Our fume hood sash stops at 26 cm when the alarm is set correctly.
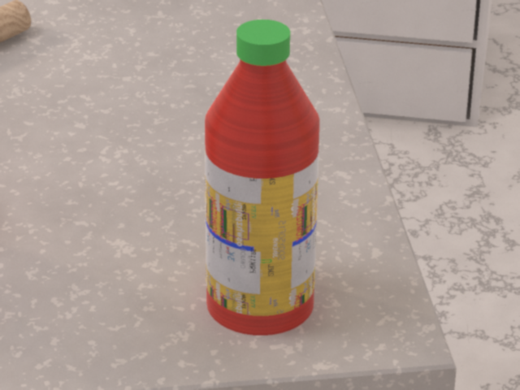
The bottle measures 6.5 cm across.
